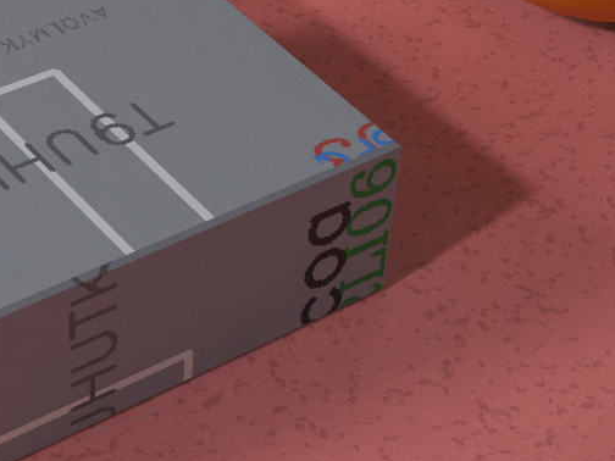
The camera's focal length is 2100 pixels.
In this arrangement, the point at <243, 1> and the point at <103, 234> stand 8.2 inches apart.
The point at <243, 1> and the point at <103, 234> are 8.2 inches apart.
